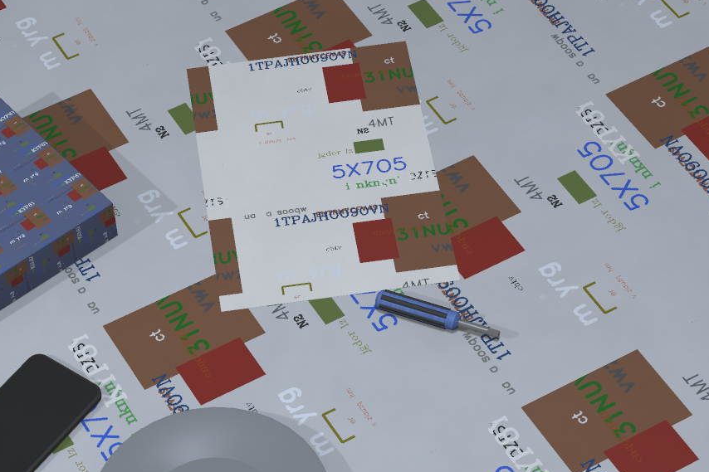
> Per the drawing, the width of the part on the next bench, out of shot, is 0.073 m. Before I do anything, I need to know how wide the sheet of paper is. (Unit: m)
0.21
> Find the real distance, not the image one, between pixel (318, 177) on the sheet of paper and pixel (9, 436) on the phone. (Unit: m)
0.38
